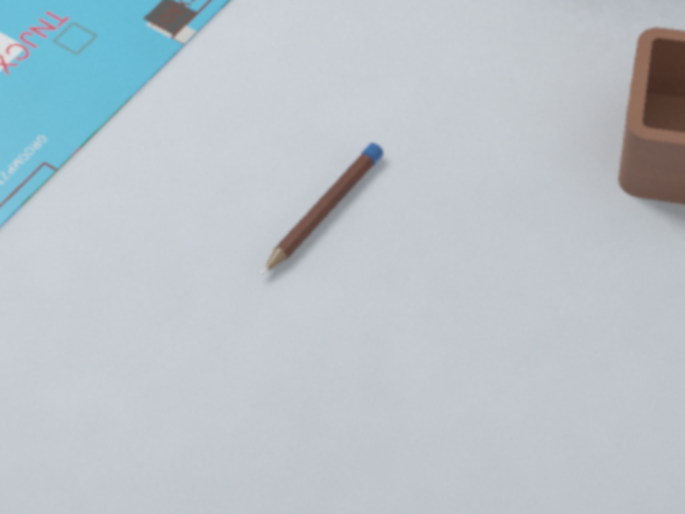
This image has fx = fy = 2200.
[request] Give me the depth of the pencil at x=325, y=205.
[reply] 951mm
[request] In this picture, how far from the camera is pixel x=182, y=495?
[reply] 873mm
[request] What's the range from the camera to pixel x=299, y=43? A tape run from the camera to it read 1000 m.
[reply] I think there's been a mix-up: it looks like 1018mm, not 1000 m.
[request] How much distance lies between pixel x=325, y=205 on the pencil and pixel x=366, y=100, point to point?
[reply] 70mm
